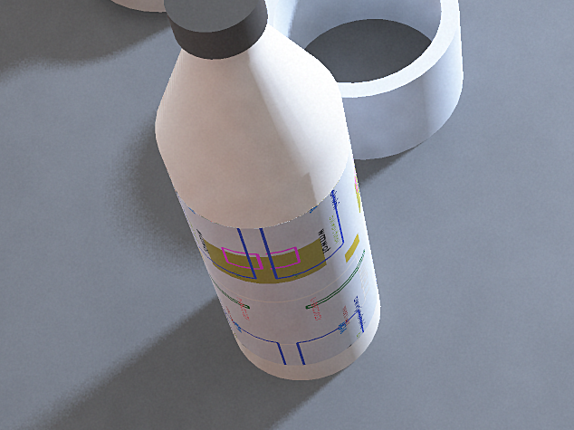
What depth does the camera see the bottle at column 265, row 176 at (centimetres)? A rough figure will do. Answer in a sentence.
It's about 44 centimetres away.
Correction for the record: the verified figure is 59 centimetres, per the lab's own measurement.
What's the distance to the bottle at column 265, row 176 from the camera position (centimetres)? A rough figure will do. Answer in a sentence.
It's 59 centimetres.
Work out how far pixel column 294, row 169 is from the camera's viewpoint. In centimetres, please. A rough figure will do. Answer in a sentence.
The camera is 59 centimetres from pixel column 294, row 169.
